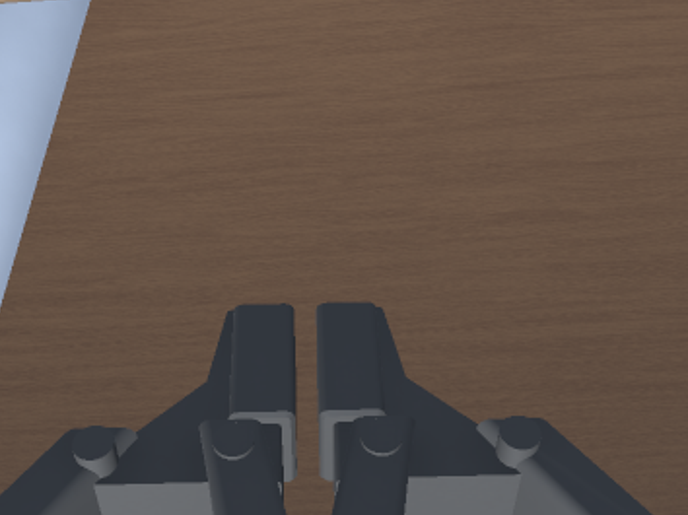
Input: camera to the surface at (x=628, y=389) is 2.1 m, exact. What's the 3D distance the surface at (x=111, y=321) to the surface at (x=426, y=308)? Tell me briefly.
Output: 0.58 m
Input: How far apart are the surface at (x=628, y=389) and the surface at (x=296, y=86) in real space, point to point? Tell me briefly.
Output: 0.99 m
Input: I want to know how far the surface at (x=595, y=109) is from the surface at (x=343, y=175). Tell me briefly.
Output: It comes to 0.41 m.
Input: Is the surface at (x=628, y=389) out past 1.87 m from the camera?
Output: Yes
